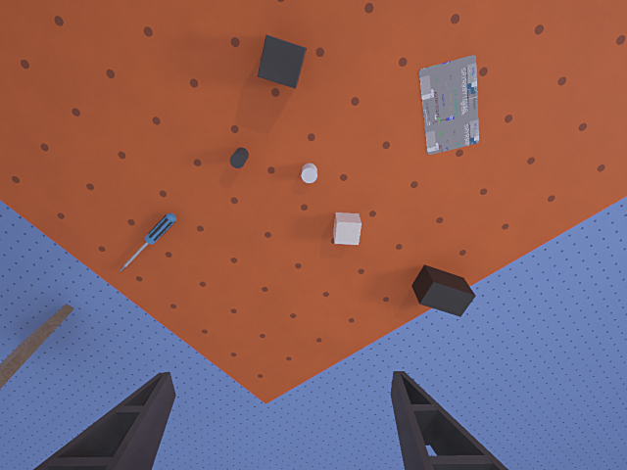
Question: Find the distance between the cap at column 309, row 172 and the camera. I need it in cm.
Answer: 37.2 cm.

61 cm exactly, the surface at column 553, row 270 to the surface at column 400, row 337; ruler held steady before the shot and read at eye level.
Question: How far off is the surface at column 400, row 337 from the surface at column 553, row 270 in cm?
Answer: 61 cm.

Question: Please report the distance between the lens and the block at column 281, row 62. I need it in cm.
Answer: 29.6 cm.

